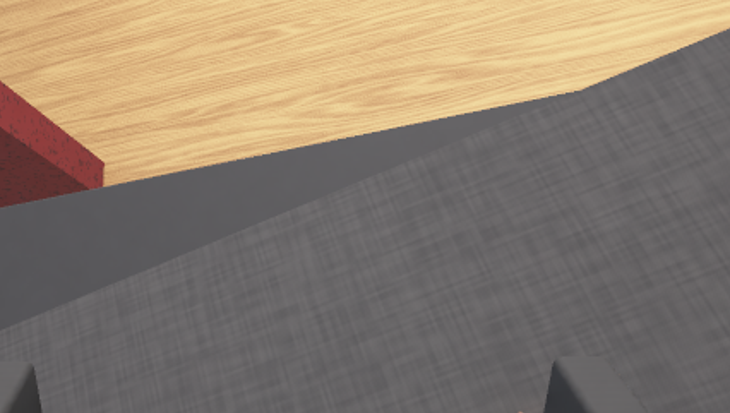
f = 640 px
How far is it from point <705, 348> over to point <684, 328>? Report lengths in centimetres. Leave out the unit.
1.1
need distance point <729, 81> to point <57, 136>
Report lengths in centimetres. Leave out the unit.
123.6
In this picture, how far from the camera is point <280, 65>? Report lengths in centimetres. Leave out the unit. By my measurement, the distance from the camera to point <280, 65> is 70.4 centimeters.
70.4
